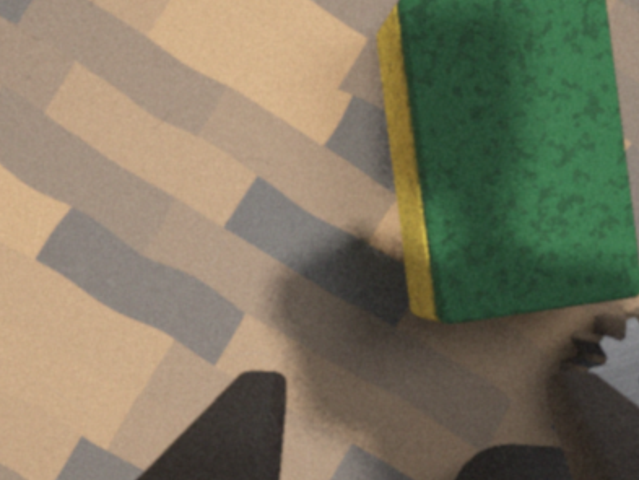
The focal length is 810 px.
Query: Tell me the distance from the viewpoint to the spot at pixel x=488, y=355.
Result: 25.8 cm
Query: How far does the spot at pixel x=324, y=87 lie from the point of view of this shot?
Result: 25.4 cm
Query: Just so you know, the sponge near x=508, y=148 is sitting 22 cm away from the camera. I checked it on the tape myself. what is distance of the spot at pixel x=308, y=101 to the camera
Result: 25.2 cm
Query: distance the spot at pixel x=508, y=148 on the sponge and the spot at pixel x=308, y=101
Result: 6.6 cm
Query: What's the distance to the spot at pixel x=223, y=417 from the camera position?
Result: 8.8 cm
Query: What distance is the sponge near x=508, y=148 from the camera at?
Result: 22 cm
